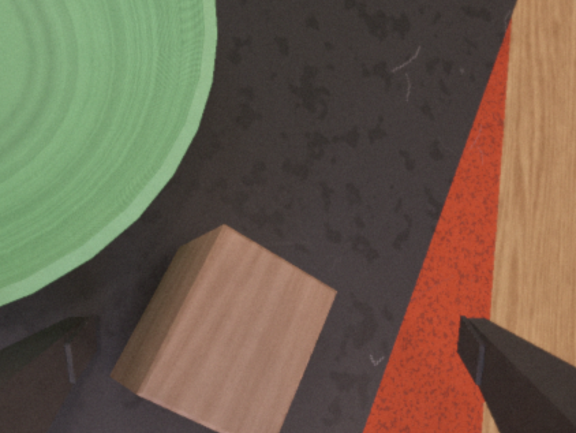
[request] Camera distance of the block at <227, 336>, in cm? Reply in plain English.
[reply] The camera depth at the block at <227, 336> is 11.3 cm.
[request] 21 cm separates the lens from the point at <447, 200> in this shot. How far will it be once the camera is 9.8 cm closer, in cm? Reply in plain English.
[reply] It works out to 11.2 cm.
